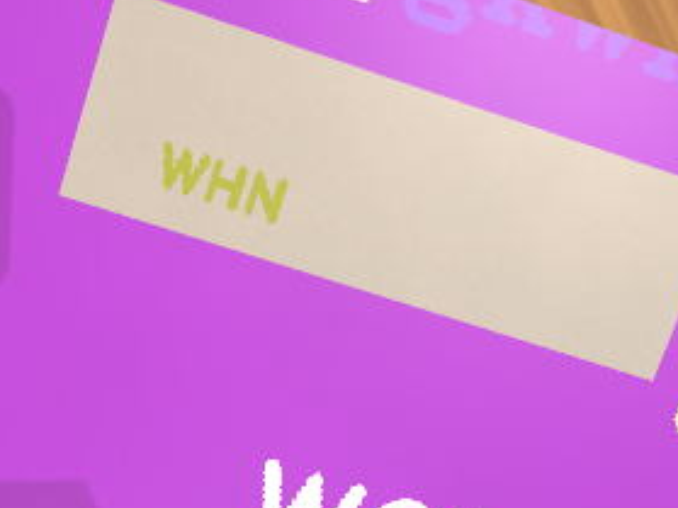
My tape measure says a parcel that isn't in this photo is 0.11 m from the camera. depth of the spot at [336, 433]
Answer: The spot at [336, 433] sits about 0.146 m away.
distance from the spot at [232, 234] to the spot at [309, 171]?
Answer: They're about 0.013 m apart.
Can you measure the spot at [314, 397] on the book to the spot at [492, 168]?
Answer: Just about 0.039 m.
